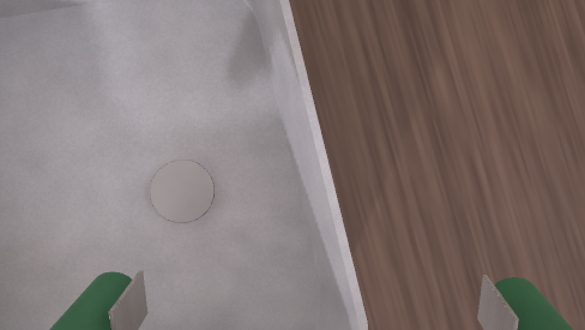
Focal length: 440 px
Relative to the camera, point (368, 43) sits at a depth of 0.159m.
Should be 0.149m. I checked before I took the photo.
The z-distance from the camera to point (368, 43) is 0.149m.
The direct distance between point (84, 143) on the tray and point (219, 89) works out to 0.043m.
